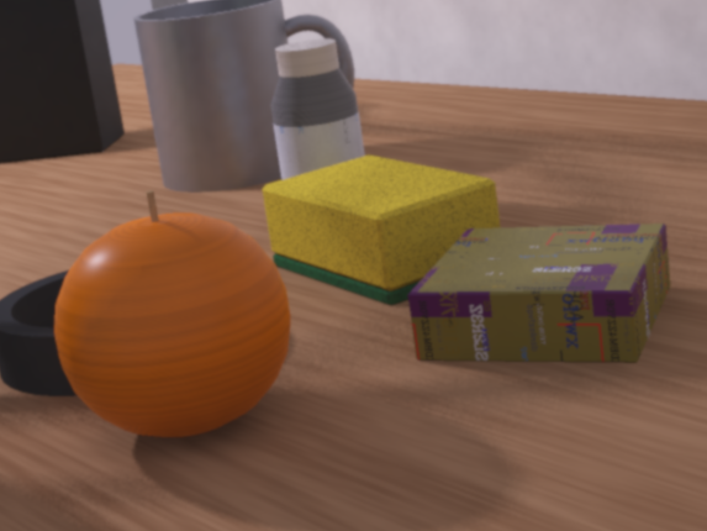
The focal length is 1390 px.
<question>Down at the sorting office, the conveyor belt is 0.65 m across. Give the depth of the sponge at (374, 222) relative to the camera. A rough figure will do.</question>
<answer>About 0.56 m from the camera.</answer>
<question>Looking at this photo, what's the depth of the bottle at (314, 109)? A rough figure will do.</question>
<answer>0.67 m.</answer>
